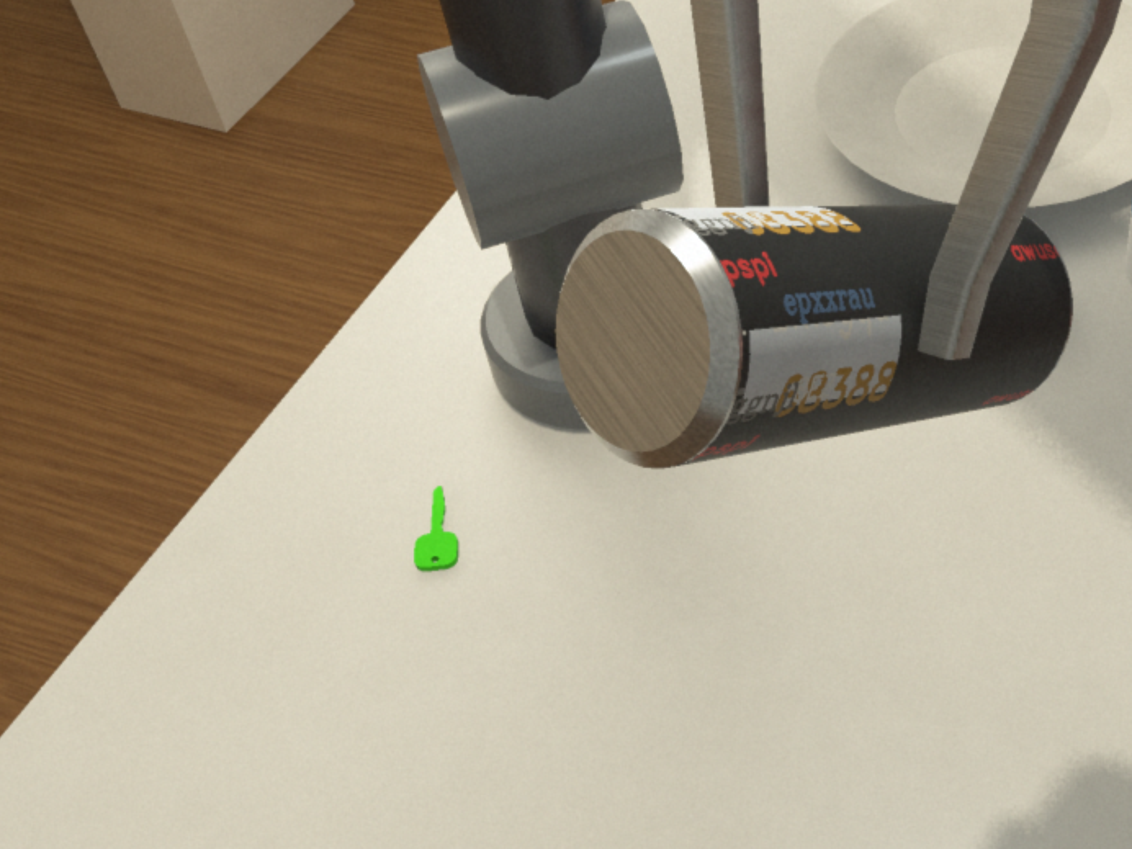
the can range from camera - 32 cm
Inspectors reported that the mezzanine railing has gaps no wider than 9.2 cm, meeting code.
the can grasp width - 5 cm
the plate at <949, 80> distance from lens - 101 cm
